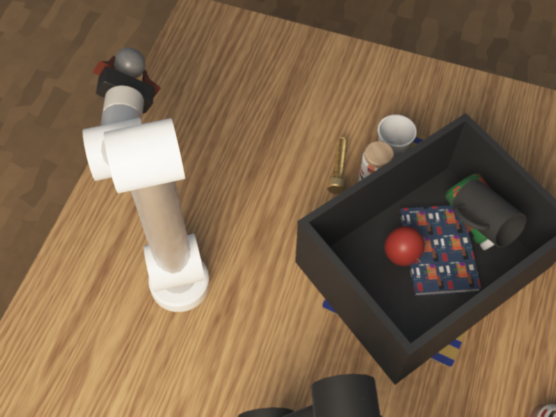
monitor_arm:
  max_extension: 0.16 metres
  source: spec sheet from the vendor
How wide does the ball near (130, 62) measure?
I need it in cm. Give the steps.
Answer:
Distance ≈ 133.0 cm
Edges: (115, 55), (144, 67)
Span in the image = √((144 - 115)² + (67 - 55)²) = 31 px
Focal length ≈ 750 px
True span = distance × span in the image / focal length = 133.0 × 31 / 750 = 5.5 cm
